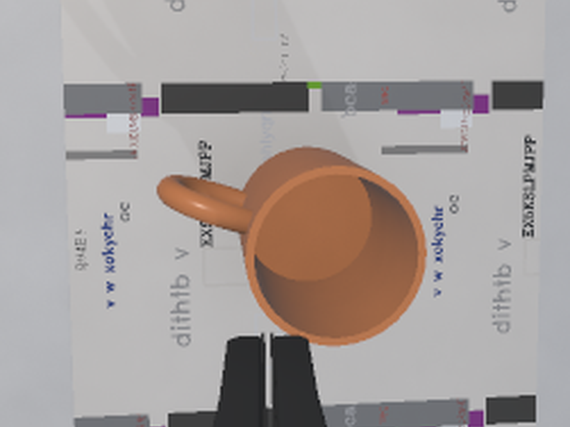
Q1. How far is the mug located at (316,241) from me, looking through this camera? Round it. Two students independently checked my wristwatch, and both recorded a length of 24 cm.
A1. 33 cm

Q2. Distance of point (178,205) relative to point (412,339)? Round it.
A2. 15 cm

